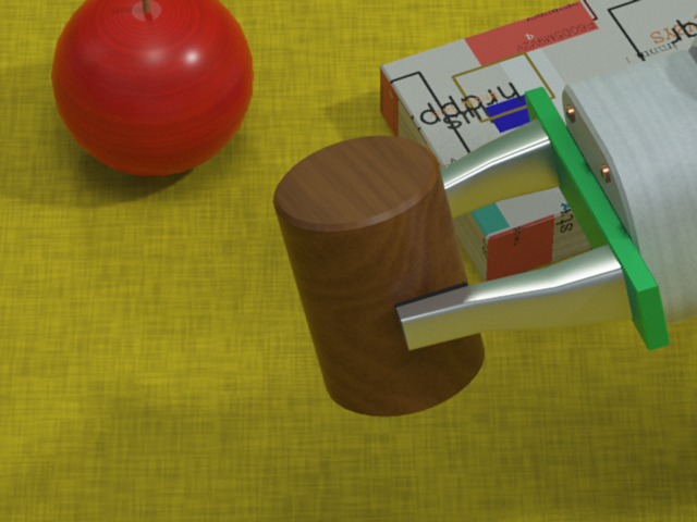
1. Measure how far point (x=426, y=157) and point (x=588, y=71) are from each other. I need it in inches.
Around 9.6 inches
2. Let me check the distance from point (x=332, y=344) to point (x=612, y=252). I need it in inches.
Around 3.1 inches
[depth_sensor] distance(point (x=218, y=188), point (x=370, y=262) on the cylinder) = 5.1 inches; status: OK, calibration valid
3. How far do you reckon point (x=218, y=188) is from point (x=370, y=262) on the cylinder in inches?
5.1 inches
